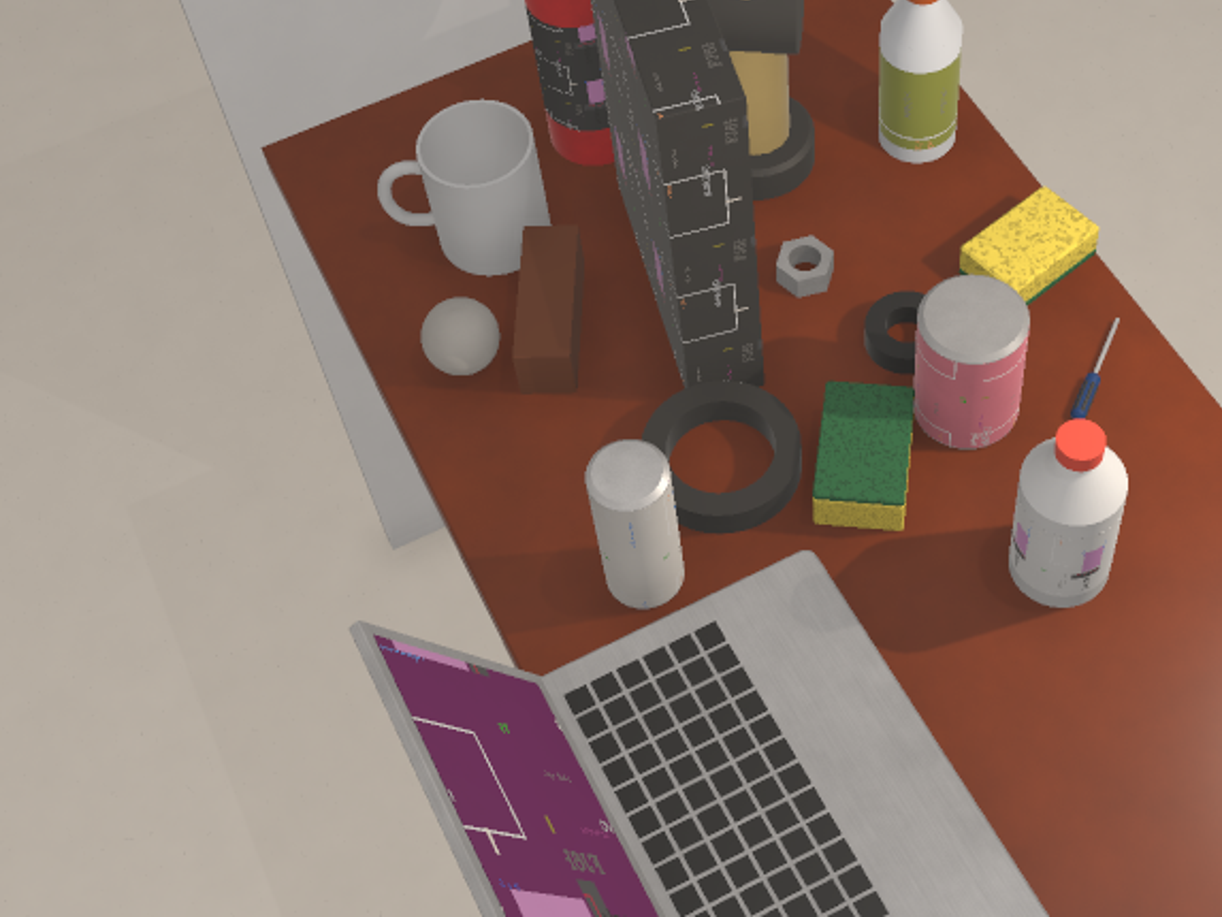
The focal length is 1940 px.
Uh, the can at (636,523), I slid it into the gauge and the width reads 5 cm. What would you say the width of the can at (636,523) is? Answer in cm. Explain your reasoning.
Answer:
True span = 5.0 cm (as stated)
So the width is 5.0 cm.
